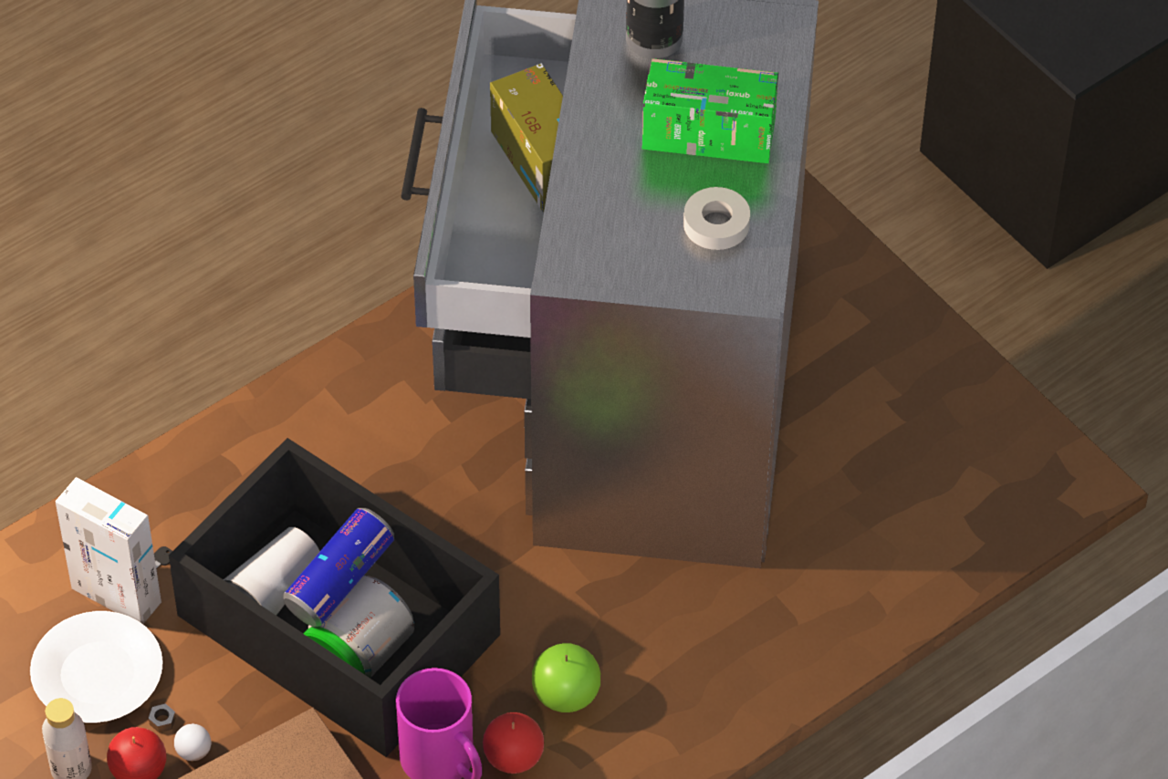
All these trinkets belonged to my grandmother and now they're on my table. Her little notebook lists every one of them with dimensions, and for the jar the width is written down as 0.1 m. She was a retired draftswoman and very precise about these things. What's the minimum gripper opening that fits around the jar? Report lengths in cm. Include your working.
Real size = 10.0 cm (as stated)
Answer: 10.0 cm
